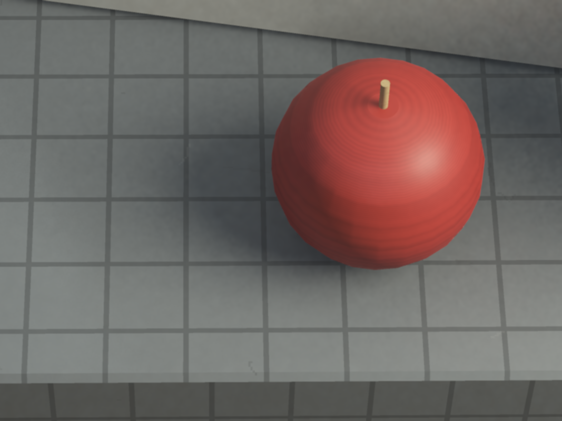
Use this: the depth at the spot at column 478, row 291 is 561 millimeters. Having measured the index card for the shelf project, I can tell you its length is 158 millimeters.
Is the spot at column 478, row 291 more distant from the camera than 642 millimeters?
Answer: No.
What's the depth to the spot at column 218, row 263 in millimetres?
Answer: The depth is 564 millimeters.
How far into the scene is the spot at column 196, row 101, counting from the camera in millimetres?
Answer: 588 millimeters from the camera.
